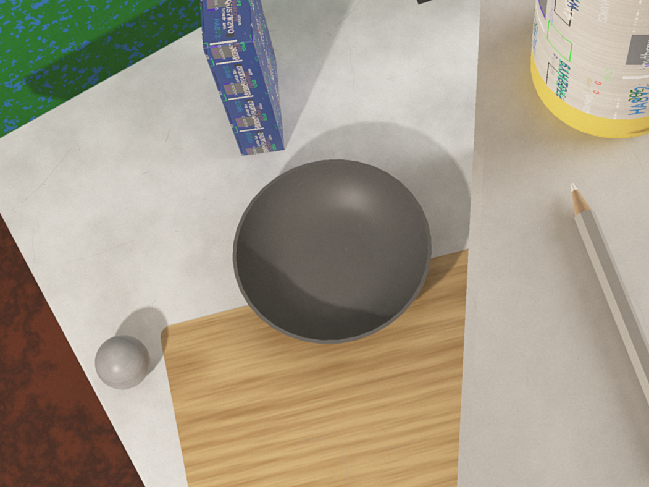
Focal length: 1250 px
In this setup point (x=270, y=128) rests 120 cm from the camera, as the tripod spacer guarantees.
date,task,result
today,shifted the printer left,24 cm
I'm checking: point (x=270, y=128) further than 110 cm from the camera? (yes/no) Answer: Yes.
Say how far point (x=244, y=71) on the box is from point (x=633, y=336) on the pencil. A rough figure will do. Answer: 66 cm.
